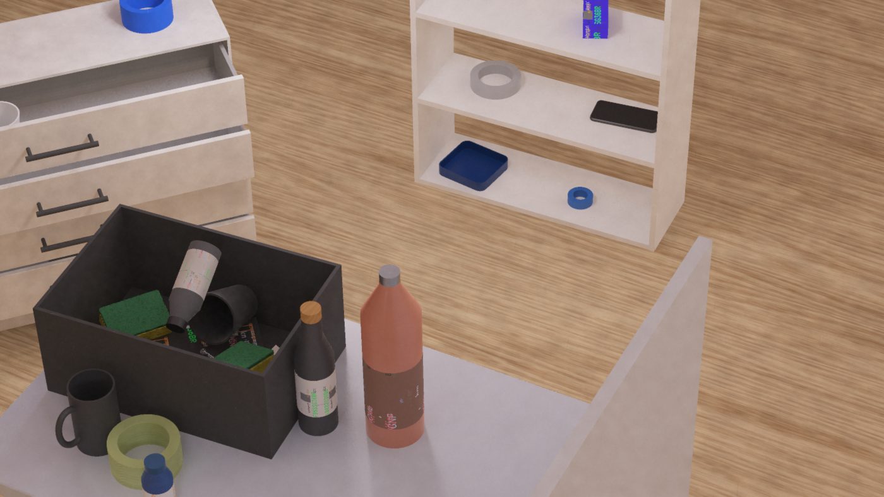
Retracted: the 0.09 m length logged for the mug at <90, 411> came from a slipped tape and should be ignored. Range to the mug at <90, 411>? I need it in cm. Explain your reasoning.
Physical size ≈ 12.6 cm
Opposite edges: (80, 450), (103, 369)
Size in the image = √((103 − 80)² + (450 − 369)²) = 84 px
Focal length ≈ 2150 px
Distance from the camera = focal length × physical size ÷ size in the image = 2150 × 12.6 ÷ 84 = 322.5 cm
